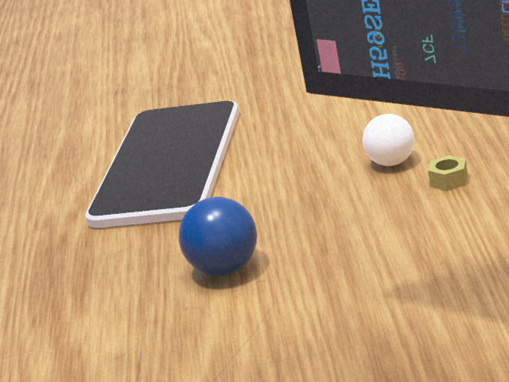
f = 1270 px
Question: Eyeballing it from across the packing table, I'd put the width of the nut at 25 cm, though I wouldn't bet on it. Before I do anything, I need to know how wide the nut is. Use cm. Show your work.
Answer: Depth ~ 68.2 cm
Opposite edges: (429, 175), (467, 170)
Size in pixels = sqrt((467 - 429)**2 + (175 - 170)**2) = 38 px
True size = depth * size in pixels / focal length = 68.2 * 38 / 1270 = 2.0 cm
